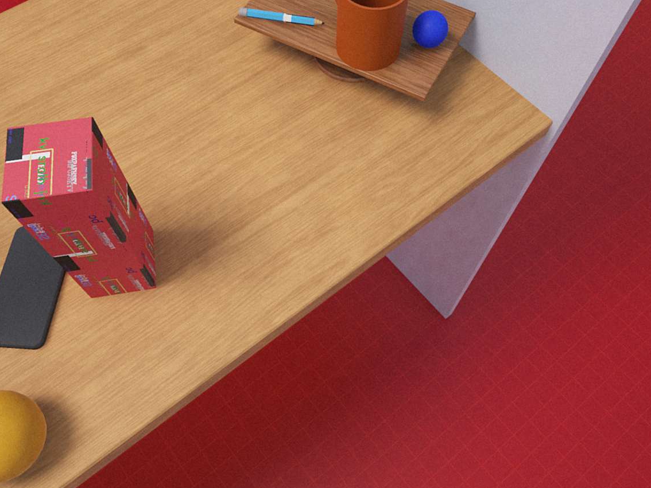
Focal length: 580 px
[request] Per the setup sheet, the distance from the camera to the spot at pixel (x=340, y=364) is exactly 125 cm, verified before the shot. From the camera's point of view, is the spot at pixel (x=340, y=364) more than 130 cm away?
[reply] no
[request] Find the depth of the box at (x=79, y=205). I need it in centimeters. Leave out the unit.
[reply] 44
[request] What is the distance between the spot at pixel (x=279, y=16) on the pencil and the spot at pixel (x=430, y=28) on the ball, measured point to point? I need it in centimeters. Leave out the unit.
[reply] 18
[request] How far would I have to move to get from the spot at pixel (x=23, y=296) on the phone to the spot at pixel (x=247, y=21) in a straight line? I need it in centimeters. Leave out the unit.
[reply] 39
